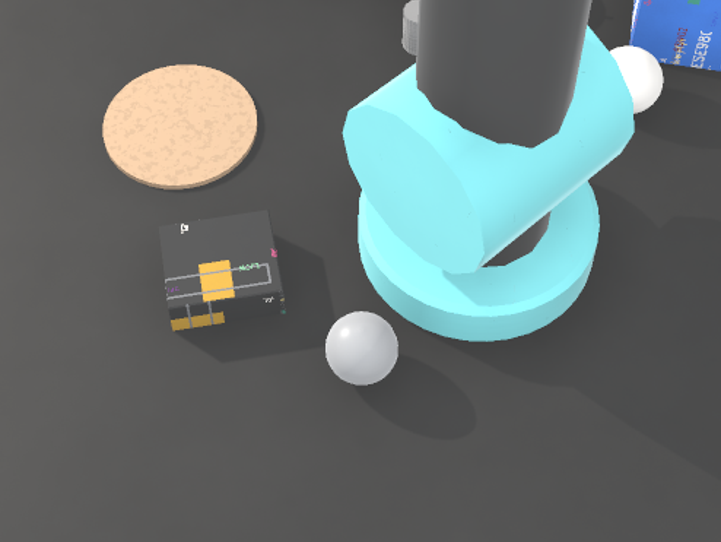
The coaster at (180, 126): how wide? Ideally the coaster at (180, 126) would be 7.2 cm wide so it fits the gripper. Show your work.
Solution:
Distance ≈ 87.9 cm
Edges: (103, 136), (255, 117)
Apparent span = sqrt((255 - 103)^2 + (136 - 117)^2) = 153 px
Focal length ≈ 1380 px
Actual span = distance * apparent span / focal length = 87.9 * 153 / 1380 = 9.7 cm
